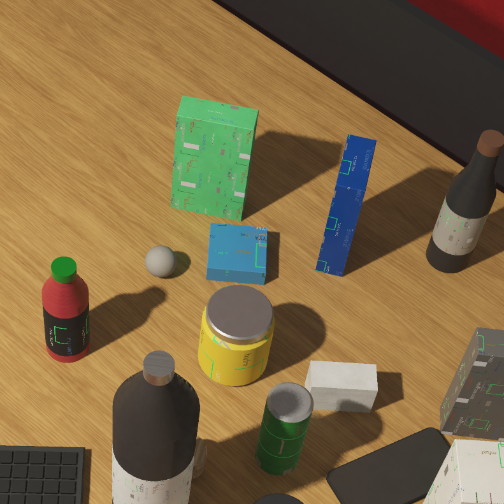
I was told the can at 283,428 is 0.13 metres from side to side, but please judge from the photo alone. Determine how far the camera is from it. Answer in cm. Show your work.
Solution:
Physical span ≈ 5.2 cm
Edge pixels: (261, 423), (305, 434)
Span in the image = sqrt((305 - 261)^2 + (434 - 423)^2) = 45 px
Focal length ≈ 1140 px
Depth = focal length * physical span / span in the image = 1140 * 5.2 / 45 = 131.7 cm
